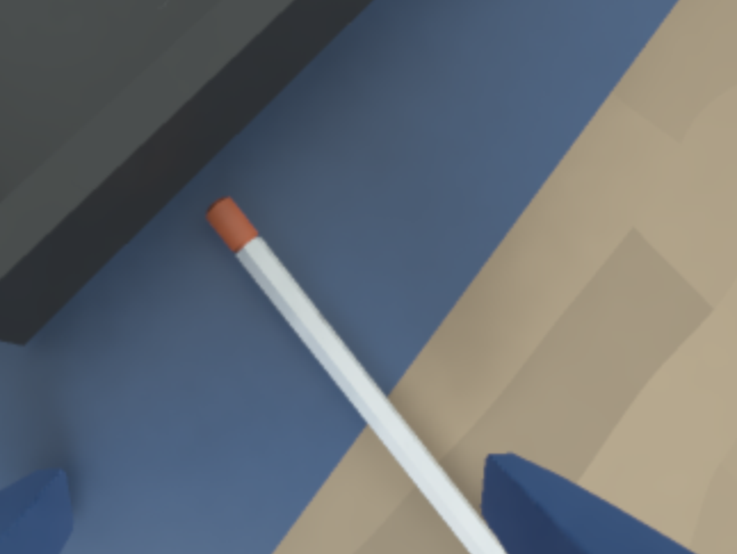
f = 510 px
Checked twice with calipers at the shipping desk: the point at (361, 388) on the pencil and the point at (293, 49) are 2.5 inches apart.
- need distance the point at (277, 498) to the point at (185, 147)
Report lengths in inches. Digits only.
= 2.6
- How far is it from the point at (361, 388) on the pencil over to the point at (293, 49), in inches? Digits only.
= 2.5
